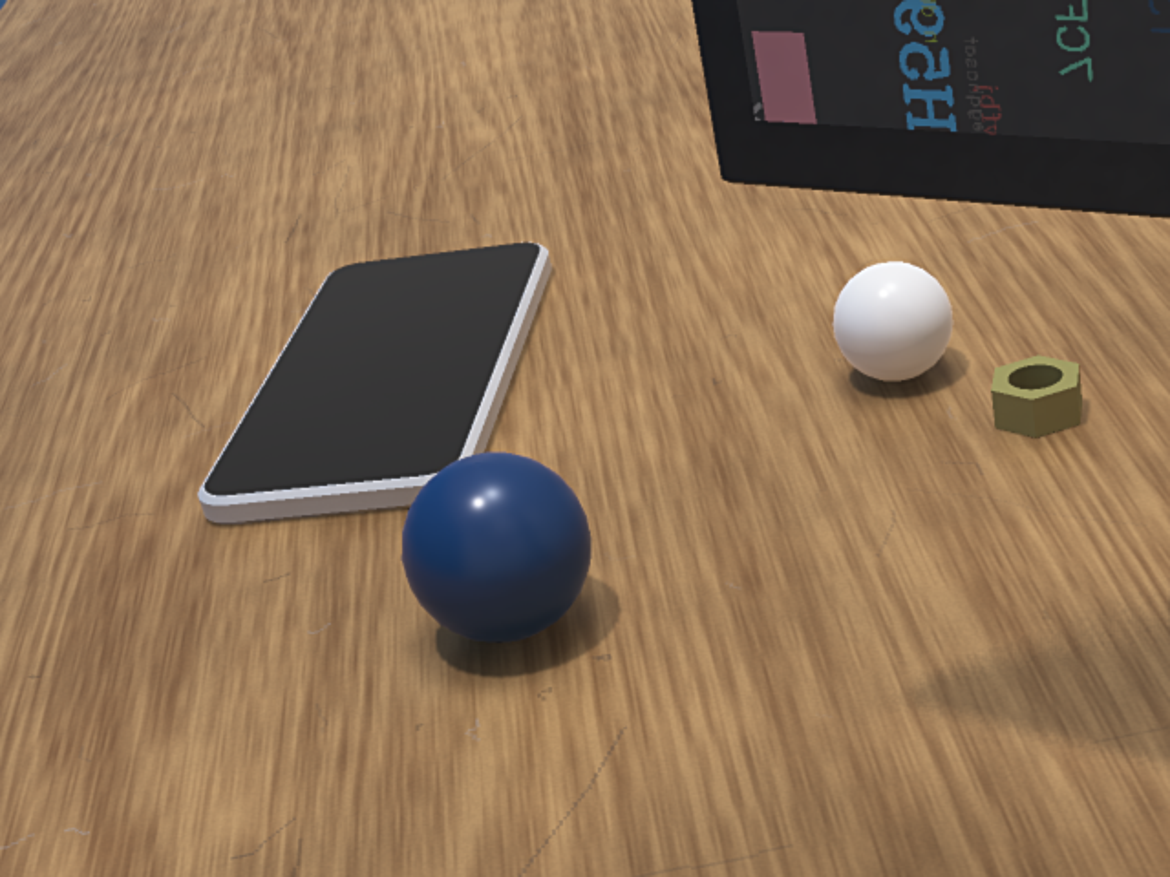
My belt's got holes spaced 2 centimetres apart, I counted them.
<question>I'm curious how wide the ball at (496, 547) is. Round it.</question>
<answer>around 4 centimetres</answer>
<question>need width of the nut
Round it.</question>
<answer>around 2 centimetres</answer>
